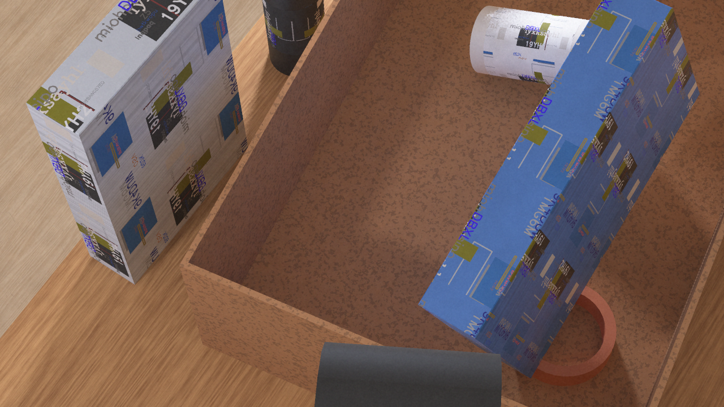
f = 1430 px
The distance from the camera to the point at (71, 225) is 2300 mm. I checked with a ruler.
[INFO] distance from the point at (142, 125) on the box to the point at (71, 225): 1149 mm
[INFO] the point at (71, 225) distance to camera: 2300 mm
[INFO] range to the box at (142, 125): 1191 mm
